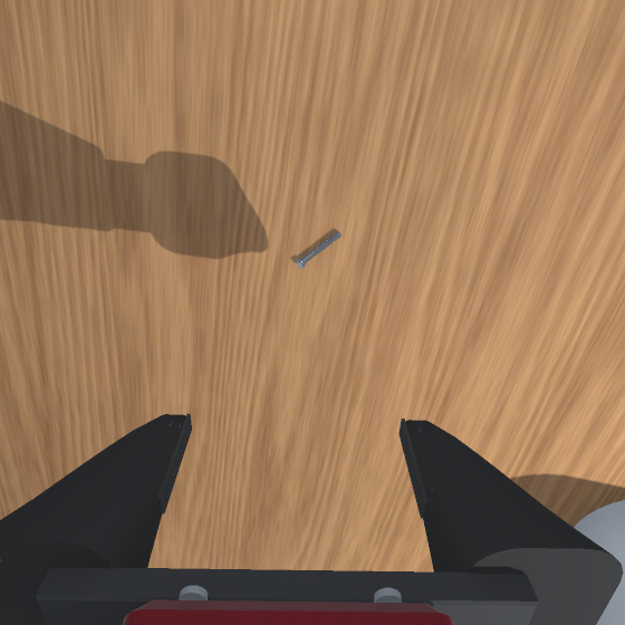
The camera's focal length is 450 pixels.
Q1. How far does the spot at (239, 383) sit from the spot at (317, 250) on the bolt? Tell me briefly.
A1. Estimated: 9.4 centimetres.

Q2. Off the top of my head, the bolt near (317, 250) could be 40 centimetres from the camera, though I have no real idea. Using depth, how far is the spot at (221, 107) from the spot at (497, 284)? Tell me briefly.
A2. Looks like 14.3 centimetres.

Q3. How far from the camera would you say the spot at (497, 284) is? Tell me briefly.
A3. Approximately 20.5 centimetres.

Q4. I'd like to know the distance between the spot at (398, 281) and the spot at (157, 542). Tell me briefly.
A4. 27.2 centimetres or so.

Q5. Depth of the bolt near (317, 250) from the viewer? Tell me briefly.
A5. Close to 20.9 centimetres.

